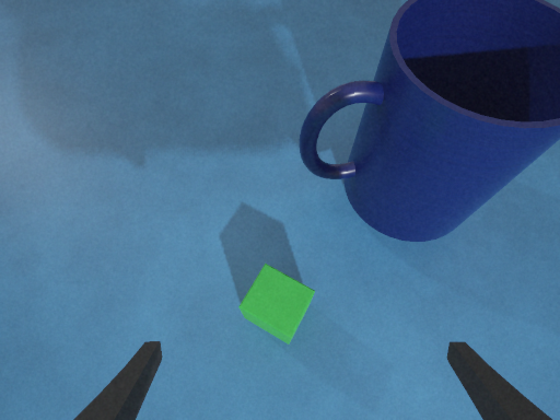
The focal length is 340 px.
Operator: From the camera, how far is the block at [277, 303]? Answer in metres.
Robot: Maybe 0.171 meters.
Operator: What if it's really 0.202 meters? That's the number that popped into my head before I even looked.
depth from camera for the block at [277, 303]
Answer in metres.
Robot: Somewhere near 0.171 meters.
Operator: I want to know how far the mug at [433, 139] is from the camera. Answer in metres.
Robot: Roughly 0.143 meters from the viewpoint.
